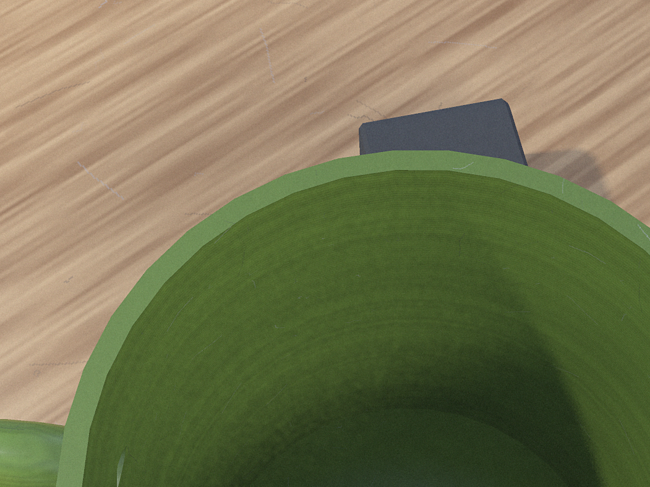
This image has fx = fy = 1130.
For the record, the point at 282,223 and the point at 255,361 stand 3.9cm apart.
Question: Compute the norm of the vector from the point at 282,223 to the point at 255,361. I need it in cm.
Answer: 3.9cm

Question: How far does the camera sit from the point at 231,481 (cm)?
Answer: about 21.1cm

